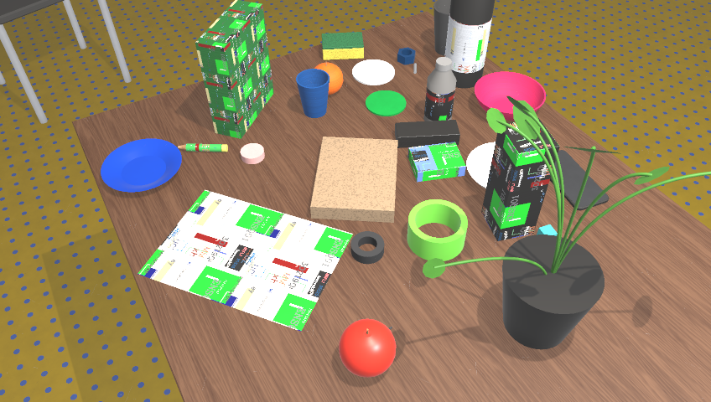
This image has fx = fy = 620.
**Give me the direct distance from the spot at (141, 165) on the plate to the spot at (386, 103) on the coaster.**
Looks like 51.5 centimetres.

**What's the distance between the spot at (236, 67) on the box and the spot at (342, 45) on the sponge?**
Just about 34.6 centimetres.

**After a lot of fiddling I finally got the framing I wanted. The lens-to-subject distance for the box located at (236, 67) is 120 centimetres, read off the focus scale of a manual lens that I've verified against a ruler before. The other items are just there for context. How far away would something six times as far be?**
It works out to 720 centimetres.

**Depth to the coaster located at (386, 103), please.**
137 centimetres.

